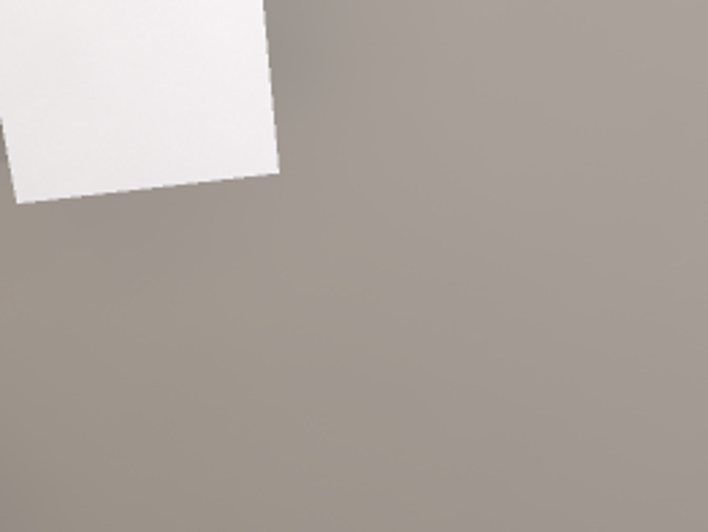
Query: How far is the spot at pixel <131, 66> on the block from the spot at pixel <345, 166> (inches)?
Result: 2 in
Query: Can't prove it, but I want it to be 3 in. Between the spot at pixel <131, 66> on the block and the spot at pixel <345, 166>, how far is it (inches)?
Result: 2 in
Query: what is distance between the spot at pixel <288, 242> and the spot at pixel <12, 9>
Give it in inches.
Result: 3 in
